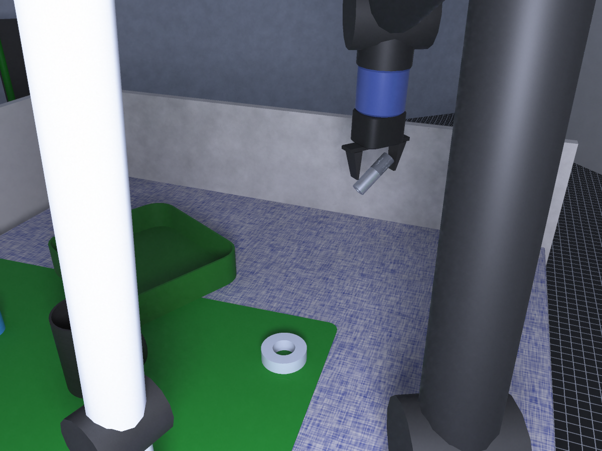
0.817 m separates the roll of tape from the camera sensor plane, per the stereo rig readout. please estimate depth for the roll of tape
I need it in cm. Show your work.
Depth = 81.7 cm (from the question)
No estimate is needed, so the answer is 81.7 cm.
